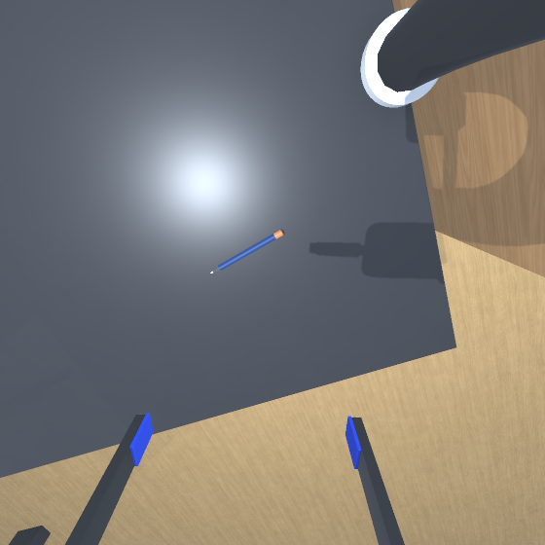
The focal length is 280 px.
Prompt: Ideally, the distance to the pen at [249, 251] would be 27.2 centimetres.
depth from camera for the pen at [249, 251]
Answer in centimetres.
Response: 40.8

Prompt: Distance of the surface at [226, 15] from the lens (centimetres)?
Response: 31.6

